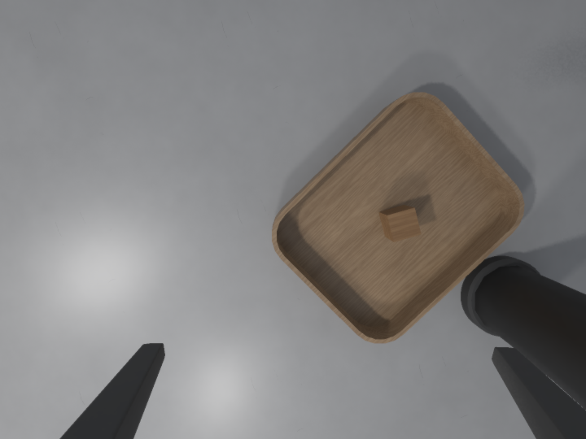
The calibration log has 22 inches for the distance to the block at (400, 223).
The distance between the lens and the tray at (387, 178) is 24 inches.
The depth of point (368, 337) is 23 inches.
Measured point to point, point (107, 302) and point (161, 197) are 7 inches apart.
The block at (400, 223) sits 22 inches from the camera.
